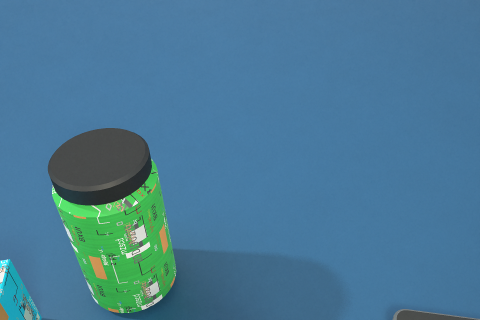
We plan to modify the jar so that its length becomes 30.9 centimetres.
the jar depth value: 27.1 centimetres
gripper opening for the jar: 6.2 centimetres
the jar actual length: 13.1 centimetres
